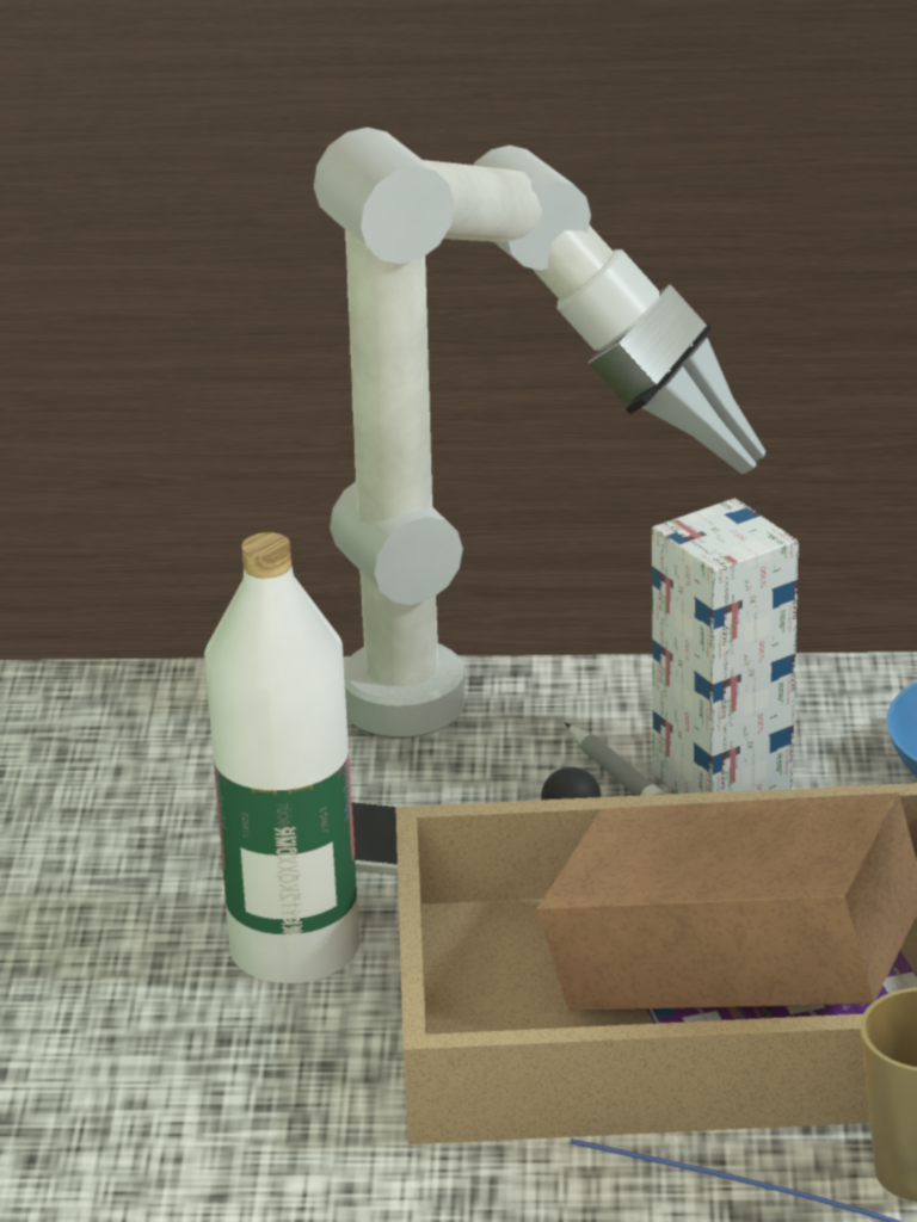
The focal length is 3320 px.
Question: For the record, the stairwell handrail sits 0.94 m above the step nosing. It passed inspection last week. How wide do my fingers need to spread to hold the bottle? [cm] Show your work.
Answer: Depth ~ 213.8 cm
Edge pixels: (214, 762), (347, 753)
Apparent size = sqrt((347 - 214)**2 + (762 - 753)**2) = 133 px
Actual size = depth * apparent size / focal length = 213.8 * 133 / 3320 = 8.6 cm
